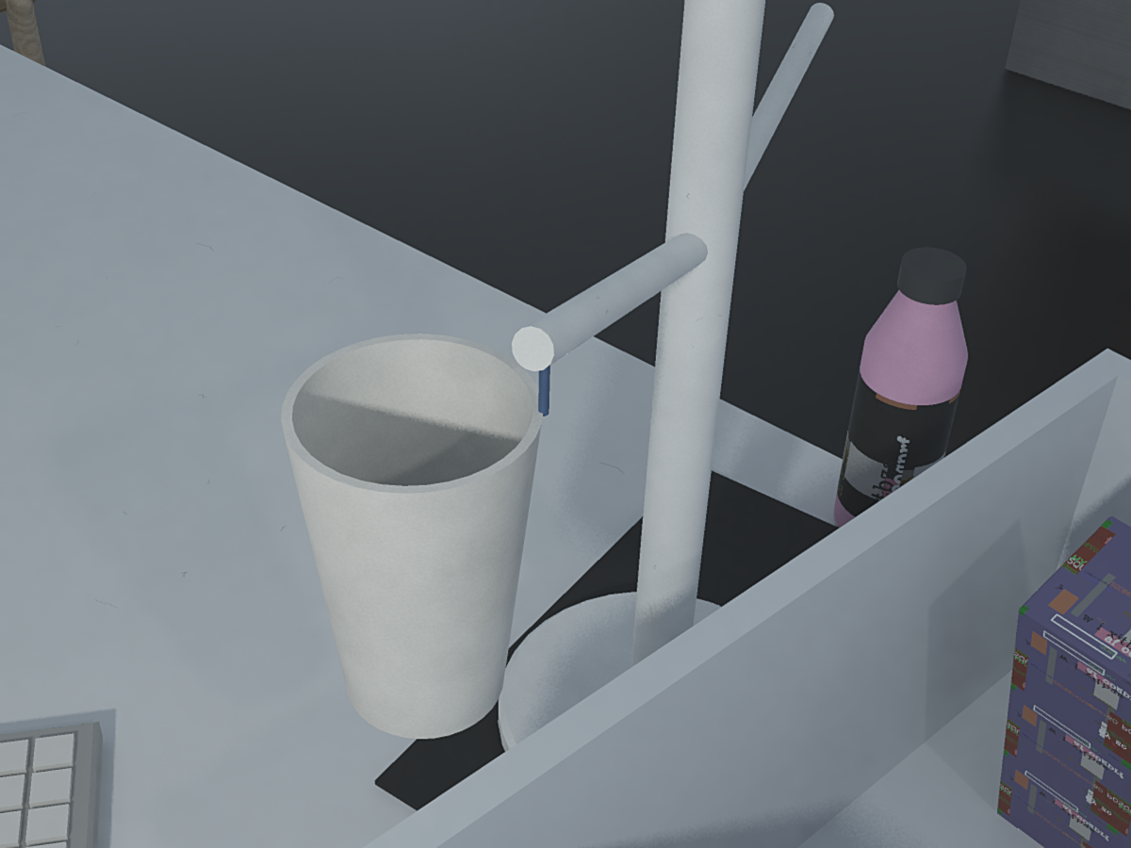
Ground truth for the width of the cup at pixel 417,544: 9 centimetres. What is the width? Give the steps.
Real size ~ 9.0 cm (your figure)
So the width is 9.0 cm.
